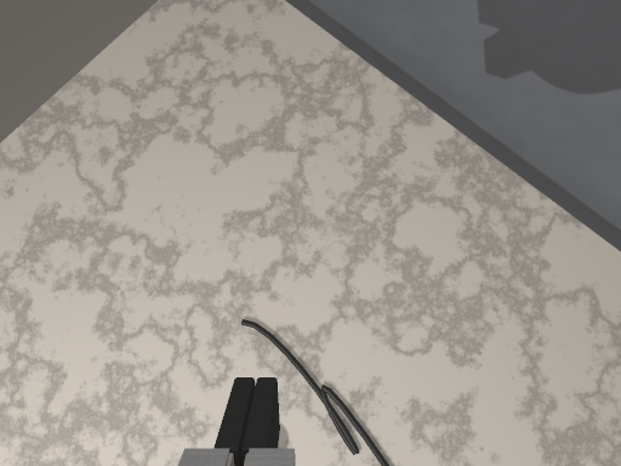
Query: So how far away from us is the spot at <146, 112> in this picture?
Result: 49.8 cm
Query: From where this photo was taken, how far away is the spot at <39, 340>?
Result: 44.3 cm
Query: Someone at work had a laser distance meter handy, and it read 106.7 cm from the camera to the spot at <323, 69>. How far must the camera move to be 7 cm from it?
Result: 99.7 cm
